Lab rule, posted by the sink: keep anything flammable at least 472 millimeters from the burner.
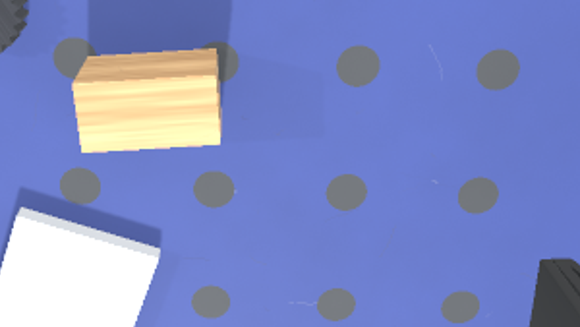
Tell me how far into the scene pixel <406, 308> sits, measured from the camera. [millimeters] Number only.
333
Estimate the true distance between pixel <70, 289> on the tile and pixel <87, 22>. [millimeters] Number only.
111
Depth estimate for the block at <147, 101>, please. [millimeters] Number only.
251
